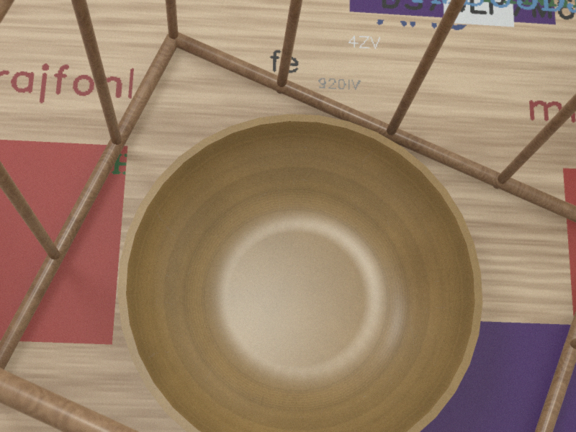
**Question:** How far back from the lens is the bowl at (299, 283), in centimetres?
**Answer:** 35.8 cm

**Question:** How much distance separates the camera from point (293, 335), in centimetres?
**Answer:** 35.2 cm

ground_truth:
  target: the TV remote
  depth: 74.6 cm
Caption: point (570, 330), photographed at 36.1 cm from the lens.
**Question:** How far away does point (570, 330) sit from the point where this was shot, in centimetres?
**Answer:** 36.1 cm

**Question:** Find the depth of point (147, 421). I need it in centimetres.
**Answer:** 34.2 cm

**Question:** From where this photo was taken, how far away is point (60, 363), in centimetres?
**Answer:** 34.5 cm

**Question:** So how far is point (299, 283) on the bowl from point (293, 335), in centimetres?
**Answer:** 2.1 cm

